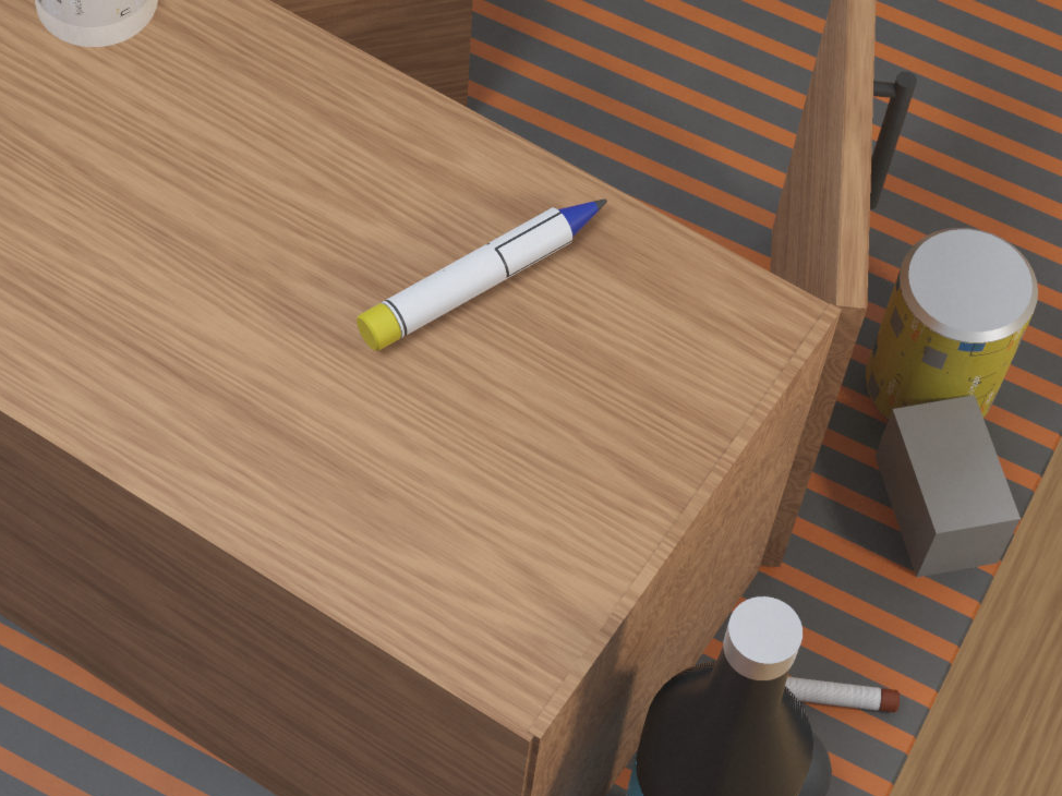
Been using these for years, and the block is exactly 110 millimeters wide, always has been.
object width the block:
110 millimeters
